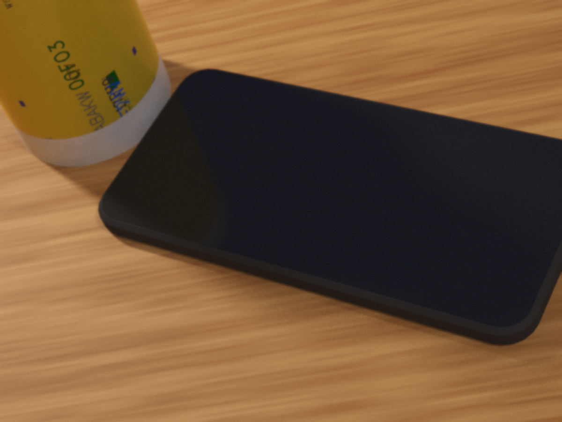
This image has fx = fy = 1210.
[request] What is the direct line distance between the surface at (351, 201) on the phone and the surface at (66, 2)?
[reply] 111 mm
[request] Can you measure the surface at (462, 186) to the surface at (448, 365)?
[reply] 61 mm
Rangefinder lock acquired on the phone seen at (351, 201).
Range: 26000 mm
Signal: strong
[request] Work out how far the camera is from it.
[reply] Roughly 386 mm. The 26000 mm figure must have the wrong number or unit.
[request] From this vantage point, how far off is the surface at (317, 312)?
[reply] 373 mm
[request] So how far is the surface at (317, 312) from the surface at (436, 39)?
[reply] 120 mm
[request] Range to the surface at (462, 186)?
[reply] 380 mm
